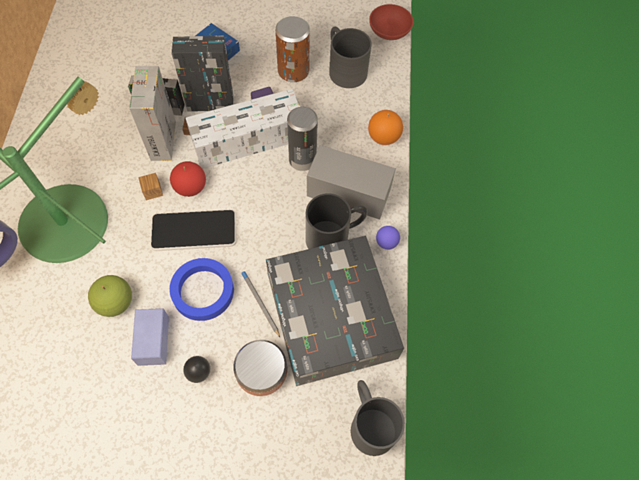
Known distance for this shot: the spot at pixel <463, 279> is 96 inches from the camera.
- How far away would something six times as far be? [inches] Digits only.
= 576
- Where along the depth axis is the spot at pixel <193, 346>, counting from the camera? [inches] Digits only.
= 48.4
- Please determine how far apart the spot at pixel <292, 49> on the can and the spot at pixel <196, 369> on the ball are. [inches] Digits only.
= 30
